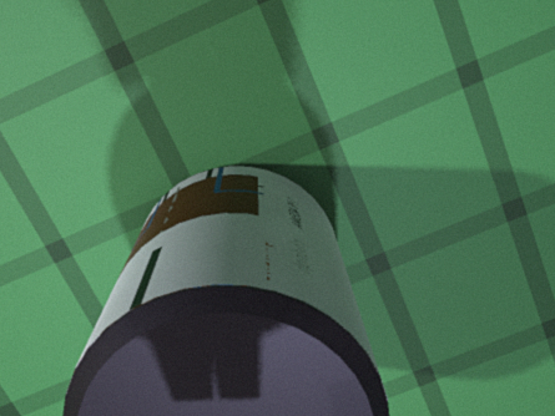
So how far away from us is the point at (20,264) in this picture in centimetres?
~24.8 centimeters.
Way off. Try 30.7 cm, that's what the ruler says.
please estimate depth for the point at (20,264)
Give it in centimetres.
30.7 centimeters.
